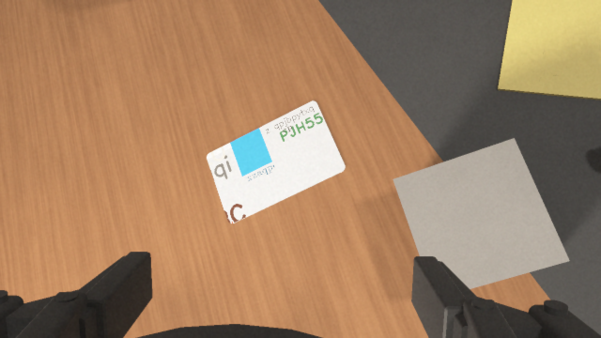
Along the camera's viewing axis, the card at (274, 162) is 31.6 cm out.
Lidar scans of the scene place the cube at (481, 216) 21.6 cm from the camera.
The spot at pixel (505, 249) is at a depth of 21 cm.
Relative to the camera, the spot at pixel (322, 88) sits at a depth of 32.1 cm.
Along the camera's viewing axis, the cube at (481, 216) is 21.6 cm out.
